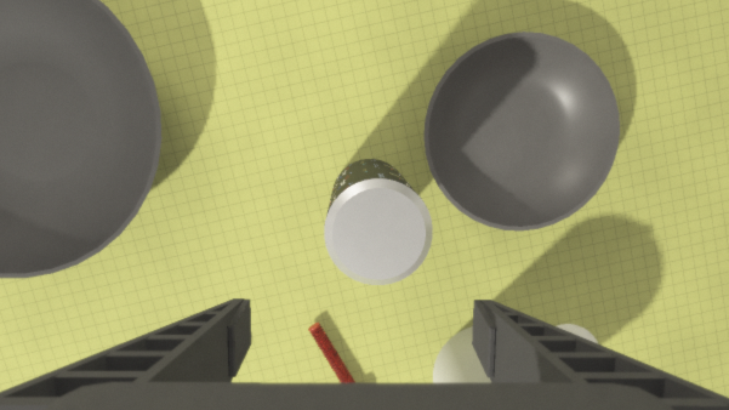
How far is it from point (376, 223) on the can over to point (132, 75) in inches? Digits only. 8
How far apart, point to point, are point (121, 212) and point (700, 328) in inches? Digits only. 16.6
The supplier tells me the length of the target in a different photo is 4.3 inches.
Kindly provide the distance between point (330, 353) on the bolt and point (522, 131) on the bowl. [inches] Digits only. 8.1
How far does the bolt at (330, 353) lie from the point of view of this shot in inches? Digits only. 16.5
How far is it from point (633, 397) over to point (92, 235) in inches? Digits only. 14.8
